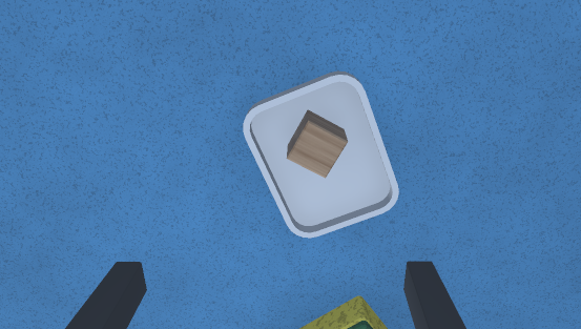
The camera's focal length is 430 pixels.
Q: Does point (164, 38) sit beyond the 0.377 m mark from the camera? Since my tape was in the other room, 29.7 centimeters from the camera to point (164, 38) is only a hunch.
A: no
